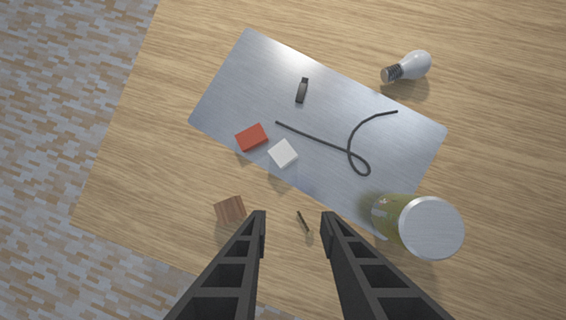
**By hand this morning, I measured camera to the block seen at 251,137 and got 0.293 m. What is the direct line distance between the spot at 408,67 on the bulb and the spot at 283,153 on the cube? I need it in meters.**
0.189 m

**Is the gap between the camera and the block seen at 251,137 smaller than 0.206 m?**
no

